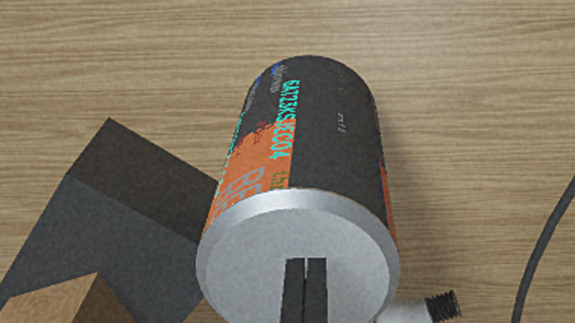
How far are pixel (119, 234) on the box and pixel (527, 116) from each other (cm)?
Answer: 20.3
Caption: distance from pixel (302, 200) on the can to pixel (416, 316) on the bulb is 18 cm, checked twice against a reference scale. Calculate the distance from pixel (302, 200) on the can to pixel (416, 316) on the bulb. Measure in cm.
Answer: 18
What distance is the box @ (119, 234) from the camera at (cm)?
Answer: 24.9
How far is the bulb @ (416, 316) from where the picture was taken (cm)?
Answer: 30.7
